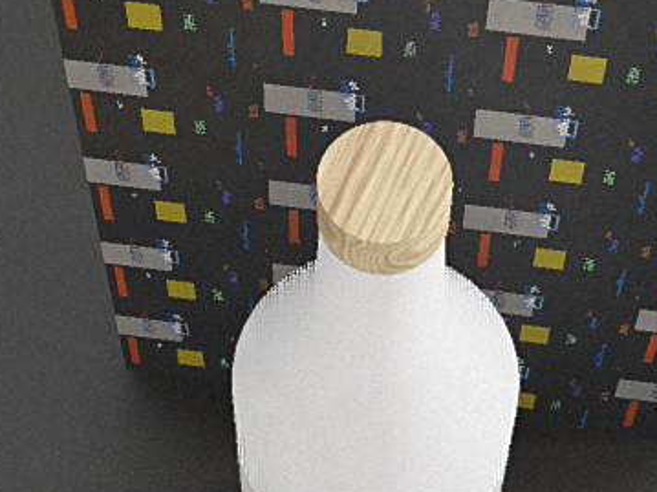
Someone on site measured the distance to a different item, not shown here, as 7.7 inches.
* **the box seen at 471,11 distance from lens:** 23.4 inches.
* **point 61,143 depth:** 34.6 inches.
